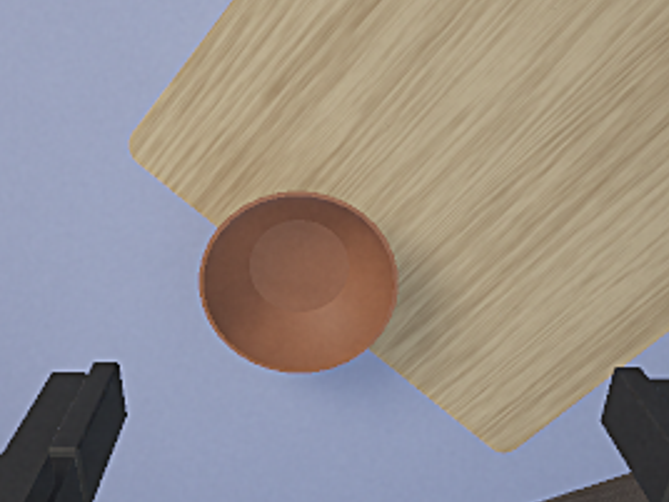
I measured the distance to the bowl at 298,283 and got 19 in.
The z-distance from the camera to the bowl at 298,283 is 19 in.
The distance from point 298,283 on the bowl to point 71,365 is 7.6 in.
